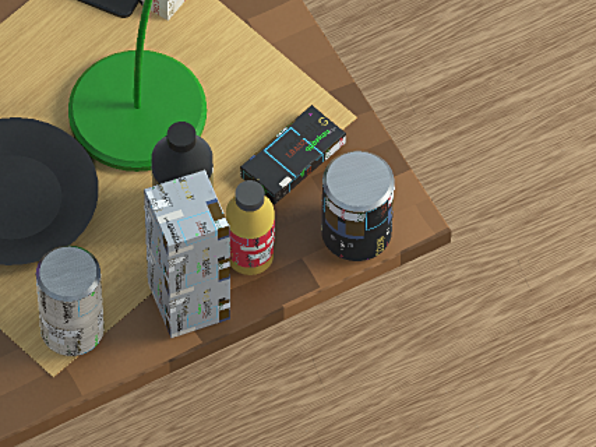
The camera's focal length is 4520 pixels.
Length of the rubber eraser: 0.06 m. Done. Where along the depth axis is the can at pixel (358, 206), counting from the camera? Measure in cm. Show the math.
Actual span: about 7.2 cm
Endpoints: (323, 206), (392, 206)
Apparent span = 392 - 323 = 69 px
Distance from the camera = focal length * actual span / apparent span = 4520 * 7.2 / 69 = 471.7 cm
